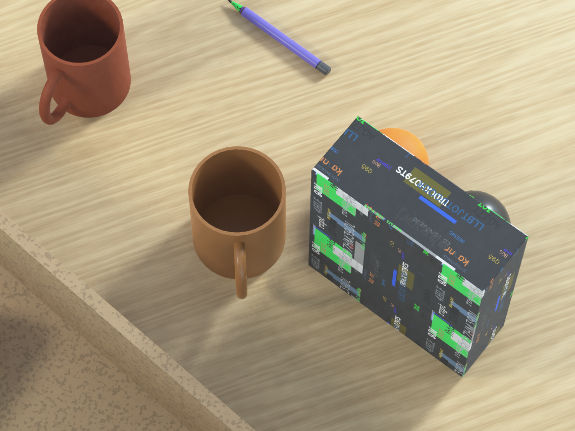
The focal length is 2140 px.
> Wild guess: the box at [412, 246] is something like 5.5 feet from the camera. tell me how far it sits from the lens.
It's 5.6 feet away.
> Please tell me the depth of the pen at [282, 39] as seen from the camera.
About 6.5 feet.
